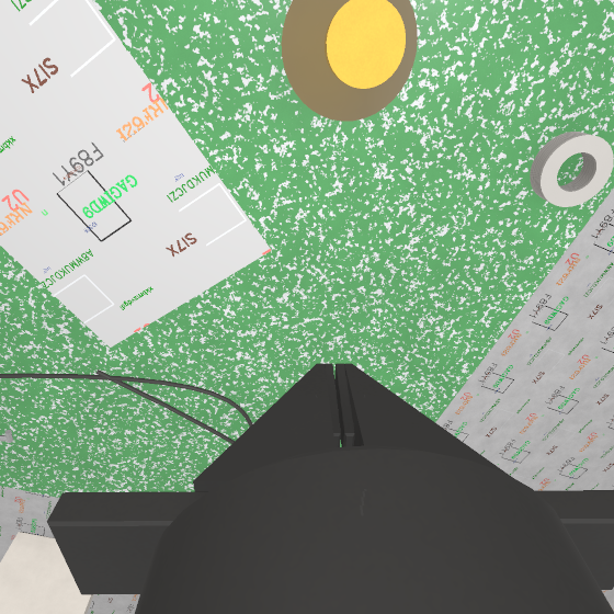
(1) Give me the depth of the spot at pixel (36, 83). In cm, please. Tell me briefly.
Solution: 32.7 cm, roughly.
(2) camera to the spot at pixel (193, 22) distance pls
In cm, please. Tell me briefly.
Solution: Approximately 31 cm.
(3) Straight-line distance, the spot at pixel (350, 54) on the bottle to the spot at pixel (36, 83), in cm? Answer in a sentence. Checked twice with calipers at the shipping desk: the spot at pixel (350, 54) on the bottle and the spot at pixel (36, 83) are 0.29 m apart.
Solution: I get 29 cm.
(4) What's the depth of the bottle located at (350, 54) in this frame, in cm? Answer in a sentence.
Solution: It's 16 cm away.
